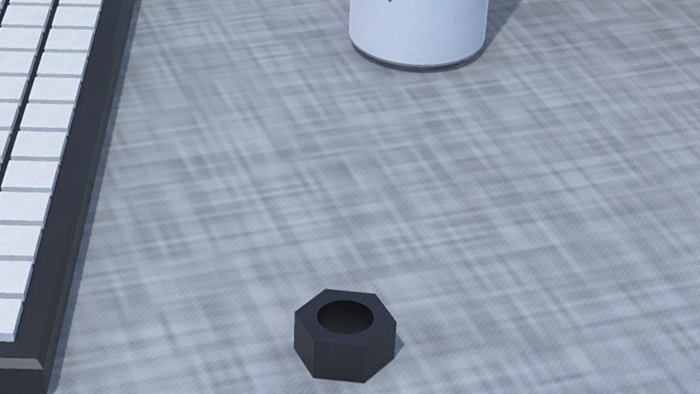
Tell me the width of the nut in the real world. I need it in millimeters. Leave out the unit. 29
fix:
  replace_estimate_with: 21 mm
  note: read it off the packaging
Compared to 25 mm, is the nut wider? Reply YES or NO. NO
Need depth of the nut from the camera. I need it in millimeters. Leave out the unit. 324
